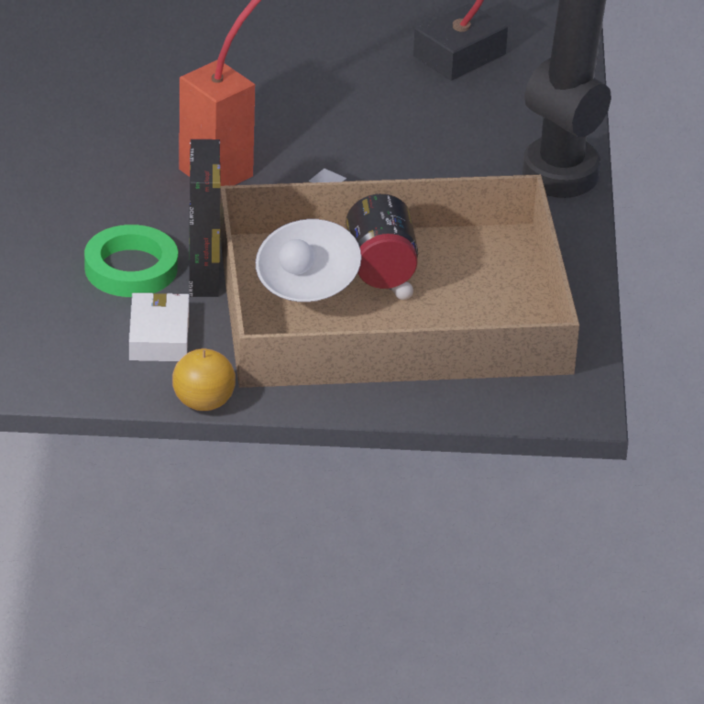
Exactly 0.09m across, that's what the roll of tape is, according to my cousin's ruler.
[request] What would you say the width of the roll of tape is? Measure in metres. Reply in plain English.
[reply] It's 0.09 meters.
